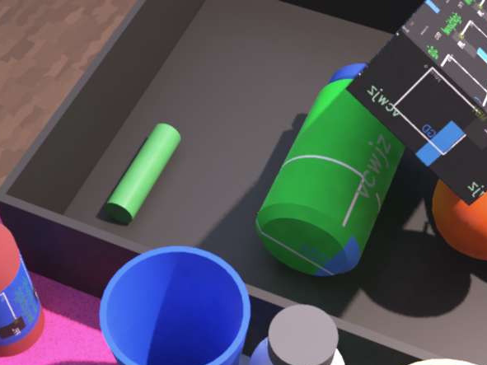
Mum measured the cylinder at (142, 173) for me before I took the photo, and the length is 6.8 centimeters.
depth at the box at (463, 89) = 32.6 centimeters
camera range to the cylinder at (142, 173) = 47.8 centimeters
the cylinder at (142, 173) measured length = 6.8 centimeters
